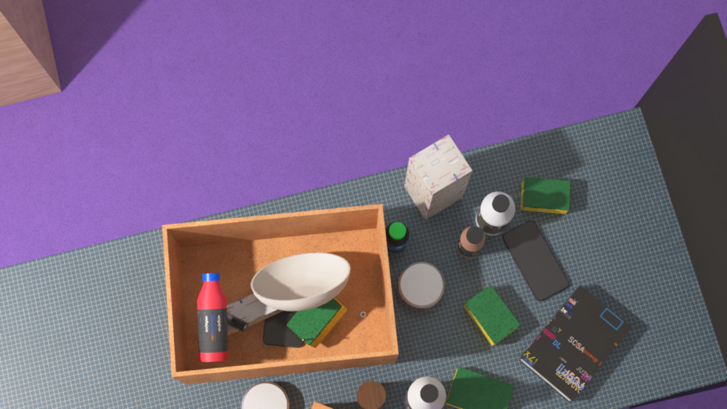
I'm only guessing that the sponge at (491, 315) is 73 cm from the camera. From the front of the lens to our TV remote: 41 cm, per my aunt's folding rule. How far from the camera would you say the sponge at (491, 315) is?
around 210 cm
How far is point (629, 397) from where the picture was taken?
around 210 cm
